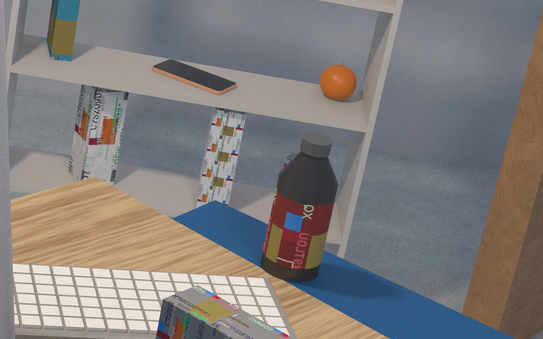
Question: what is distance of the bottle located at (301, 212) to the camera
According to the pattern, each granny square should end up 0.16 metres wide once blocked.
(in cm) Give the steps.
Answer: Physical size ≈ 5.9 cm
Opposite edges: (273, 200), (331, 213)
Size in the image = sqrt((331 - 273)^2 + (213 - 200)^2) = 59 px
Focal length ≈ 1610 px
Distance = focal length * physical size / size in the image = 1610 * 5.9 / 59 = 161.0 cm
